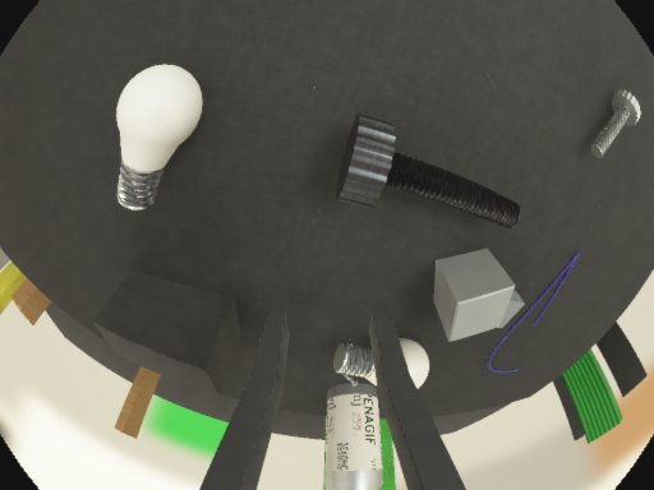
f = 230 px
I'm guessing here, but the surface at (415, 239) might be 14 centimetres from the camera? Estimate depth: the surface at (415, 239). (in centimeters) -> 13.7 centimetres.
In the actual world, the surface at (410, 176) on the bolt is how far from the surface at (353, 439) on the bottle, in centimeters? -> 25.7 centimetres.
